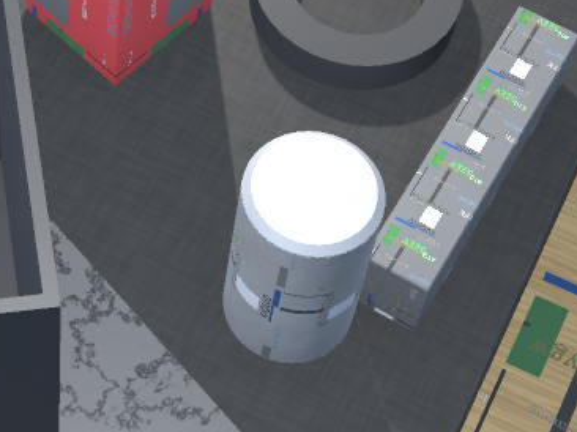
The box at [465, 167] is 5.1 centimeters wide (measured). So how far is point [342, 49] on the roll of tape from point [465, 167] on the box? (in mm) 140mm
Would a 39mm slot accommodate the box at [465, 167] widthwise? No
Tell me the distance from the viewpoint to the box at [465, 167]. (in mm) 1364mm
